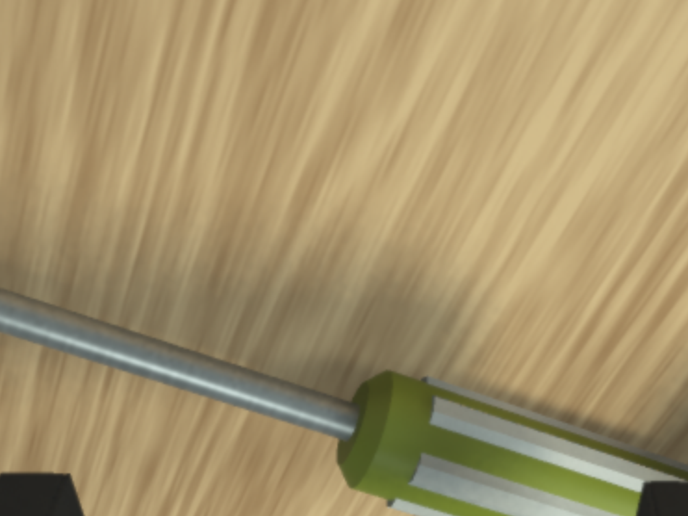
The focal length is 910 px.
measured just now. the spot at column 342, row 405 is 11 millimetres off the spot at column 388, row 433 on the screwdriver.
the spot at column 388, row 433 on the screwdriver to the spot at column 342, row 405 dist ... 11 millimetres
